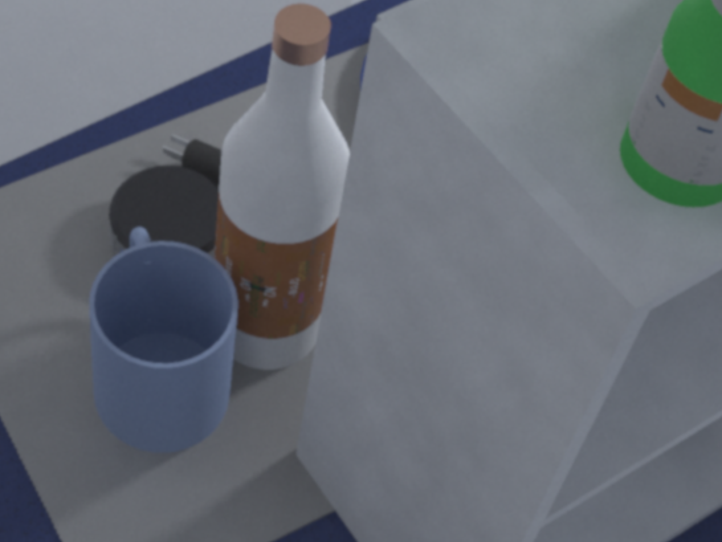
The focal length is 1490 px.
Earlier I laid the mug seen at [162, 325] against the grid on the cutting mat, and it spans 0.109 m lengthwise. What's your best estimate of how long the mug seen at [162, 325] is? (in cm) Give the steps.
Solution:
True size ≈ 10.9 cm (your figure)
No estimate is needed, so the answer is 10.9 cm.
